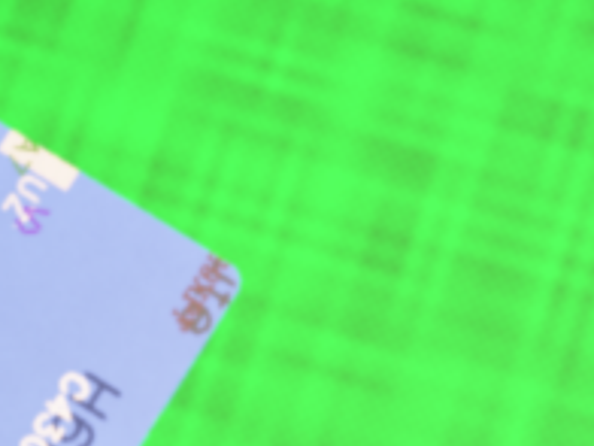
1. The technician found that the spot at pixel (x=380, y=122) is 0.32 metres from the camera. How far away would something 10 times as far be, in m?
3.2 metres
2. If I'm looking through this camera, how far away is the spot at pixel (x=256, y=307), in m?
Around 0.31 metres
